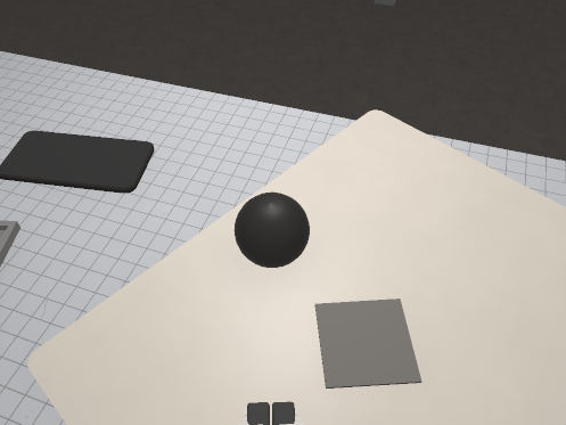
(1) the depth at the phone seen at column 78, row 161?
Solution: ~566mm
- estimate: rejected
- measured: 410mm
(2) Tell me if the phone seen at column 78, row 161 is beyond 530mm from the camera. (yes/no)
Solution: No
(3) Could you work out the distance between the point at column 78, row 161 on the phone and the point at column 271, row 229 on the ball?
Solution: ~191mm
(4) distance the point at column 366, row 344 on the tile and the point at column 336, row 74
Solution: ~1453mm
